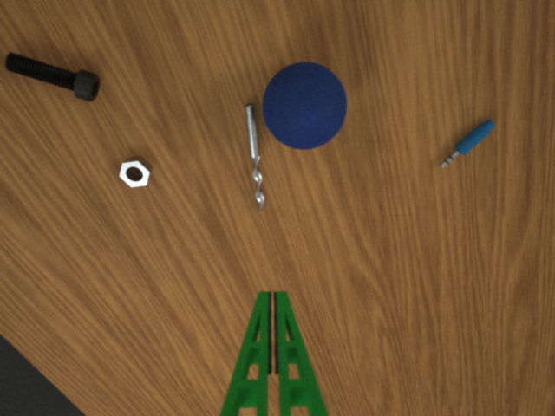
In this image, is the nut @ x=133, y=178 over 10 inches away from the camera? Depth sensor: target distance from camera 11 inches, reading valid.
Yes.
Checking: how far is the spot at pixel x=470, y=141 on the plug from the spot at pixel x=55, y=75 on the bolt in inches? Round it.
Straight line: 11 inches.
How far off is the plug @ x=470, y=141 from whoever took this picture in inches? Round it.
It's 11 inches away.
